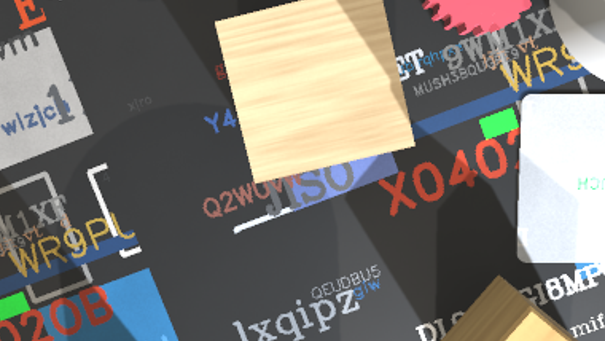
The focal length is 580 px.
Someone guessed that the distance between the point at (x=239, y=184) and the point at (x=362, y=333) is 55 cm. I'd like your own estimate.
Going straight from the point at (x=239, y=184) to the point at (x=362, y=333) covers 6.4 cm.
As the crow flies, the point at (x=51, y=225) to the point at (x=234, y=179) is 6.3 cm.
